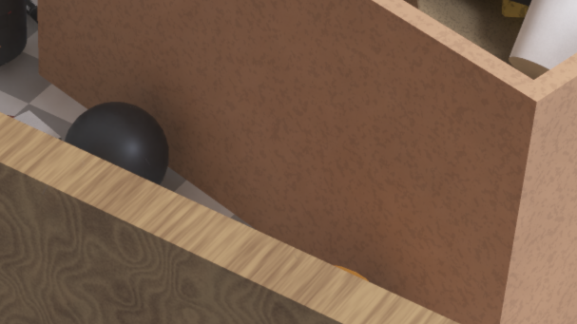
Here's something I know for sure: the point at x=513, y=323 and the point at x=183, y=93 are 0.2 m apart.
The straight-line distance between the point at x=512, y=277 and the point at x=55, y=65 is 0.3 m.
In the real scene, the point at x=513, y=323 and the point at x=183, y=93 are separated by 0.2 m, point to point.
